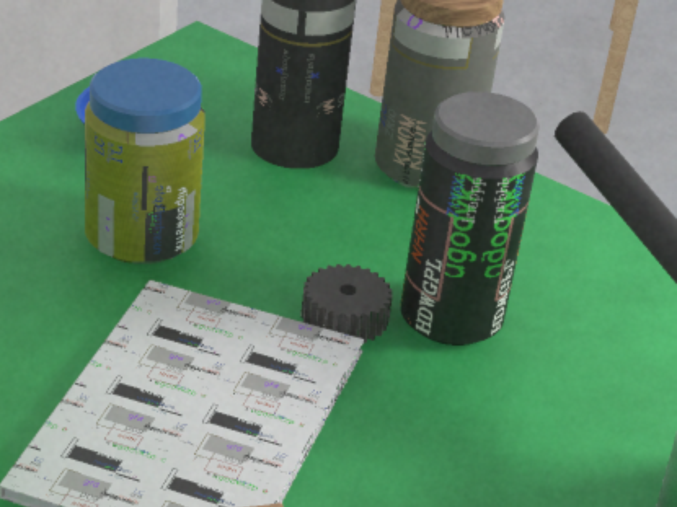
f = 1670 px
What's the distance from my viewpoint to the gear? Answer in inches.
approximately 38.2 inches
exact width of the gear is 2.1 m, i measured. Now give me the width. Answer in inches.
Roughly 2.1 inches. The 2.1 m figure must have the wrong number or unit.
